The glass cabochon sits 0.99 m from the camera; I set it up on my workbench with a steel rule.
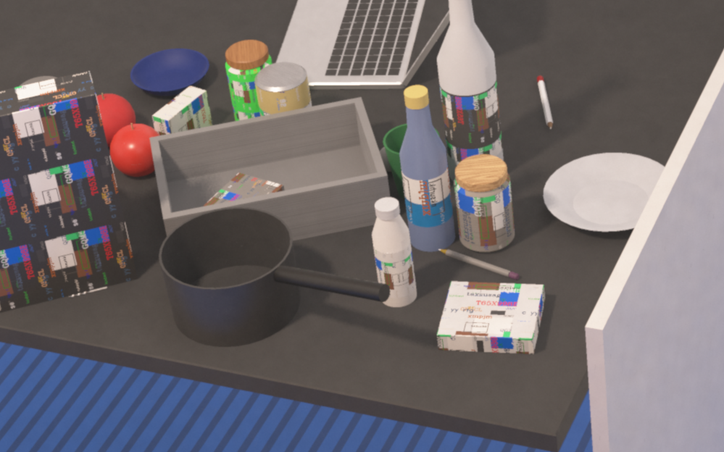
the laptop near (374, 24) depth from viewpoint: 3.1 m
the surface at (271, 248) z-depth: 2.7 m
